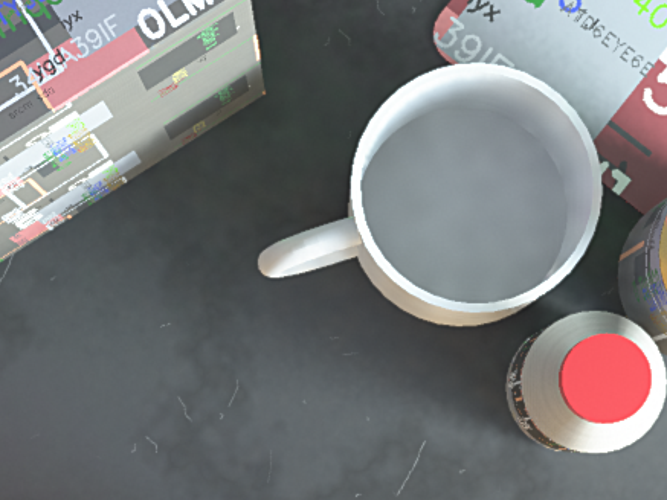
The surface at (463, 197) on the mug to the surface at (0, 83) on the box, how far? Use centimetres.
25.6 centimeters.
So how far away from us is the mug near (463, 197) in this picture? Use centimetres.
92.7 centimeters.
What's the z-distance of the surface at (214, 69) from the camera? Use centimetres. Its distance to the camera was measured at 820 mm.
82 centimeters.
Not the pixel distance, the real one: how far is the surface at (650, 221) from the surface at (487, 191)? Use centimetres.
8.8 centimeters.
